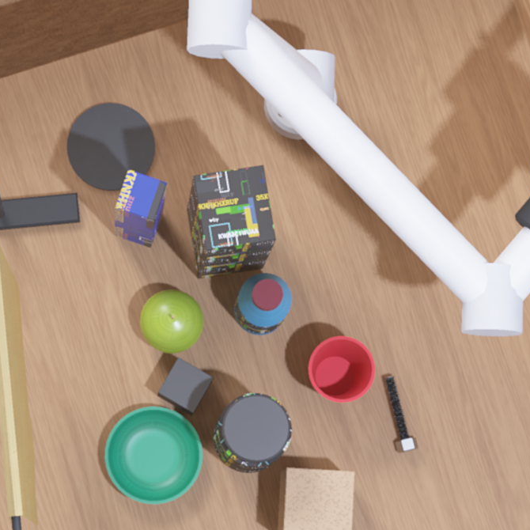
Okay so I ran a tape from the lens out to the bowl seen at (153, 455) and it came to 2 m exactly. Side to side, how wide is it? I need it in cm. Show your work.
Depth: about 200.0 cm (as stated)
Opposite edges: (105, 455), (202, 455)
Size in pixels = 202 - 105 = 97 px
Focal length: about 2420 px
Real size = depth * size in pixels / focal length = 200.0 * 97 / 2420 = 8.0 cm
